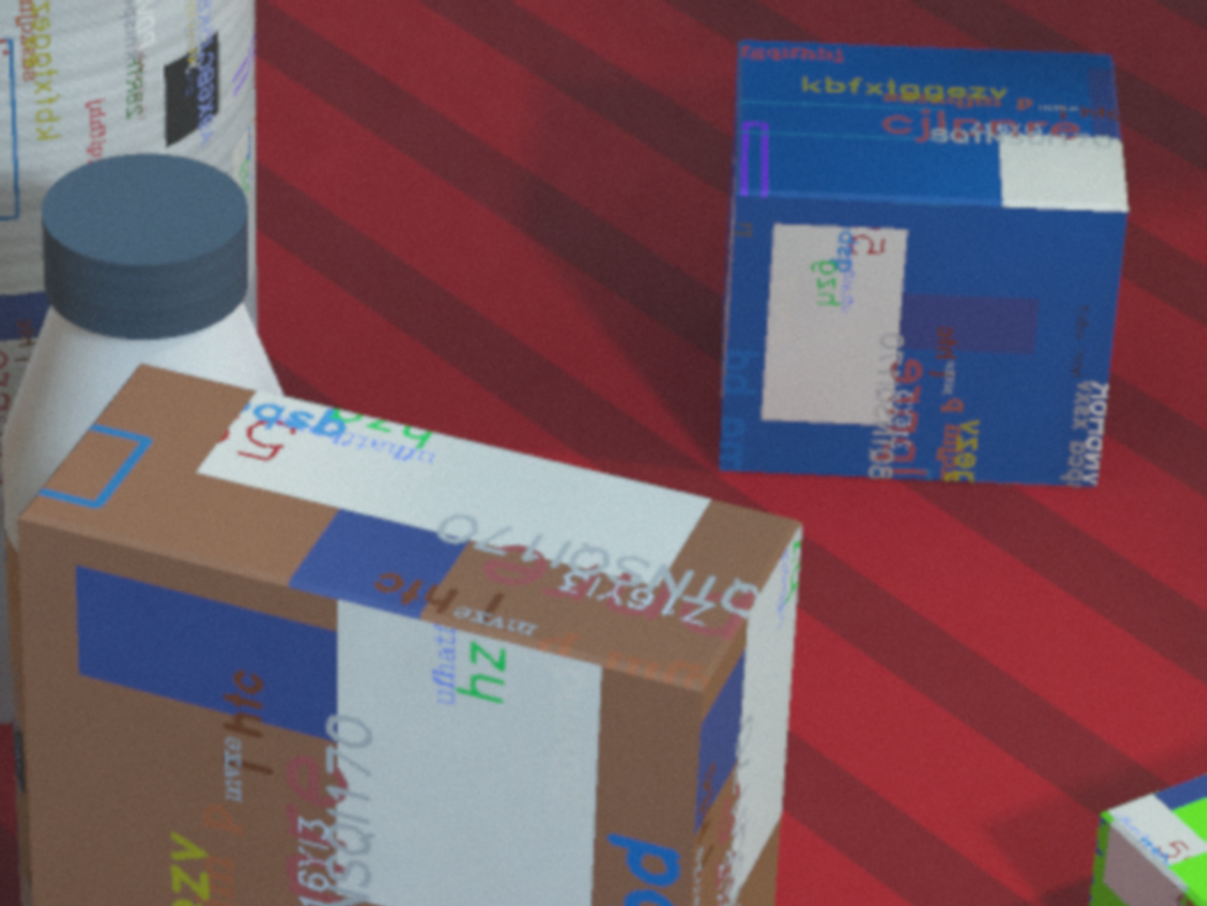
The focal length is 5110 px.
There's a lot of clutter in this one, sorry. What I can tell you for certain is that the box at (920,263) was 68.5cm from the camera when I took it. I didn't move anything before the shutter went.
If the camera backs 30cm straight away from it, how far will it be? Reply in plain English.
It works out to 98.5cm.

